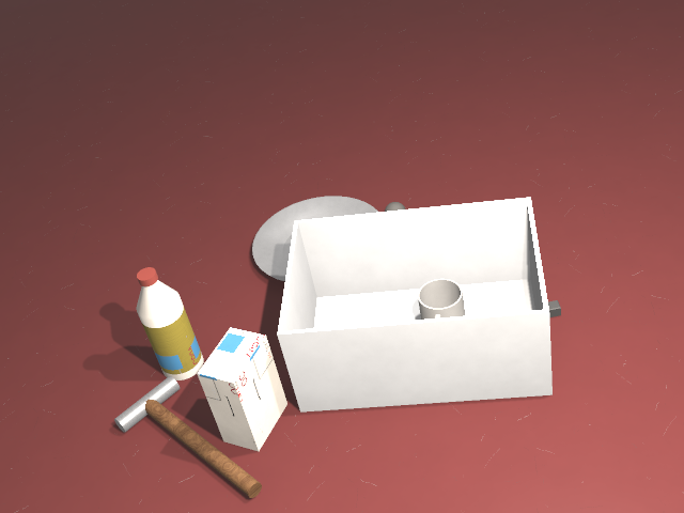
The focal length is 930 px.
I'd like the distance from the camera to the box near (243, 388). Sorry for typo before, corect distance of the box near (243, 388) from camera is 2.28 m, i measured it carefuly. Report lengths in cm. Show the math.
Distance from the camera = 228.0 cm (as stated)
So the depth is 228.0 cm.
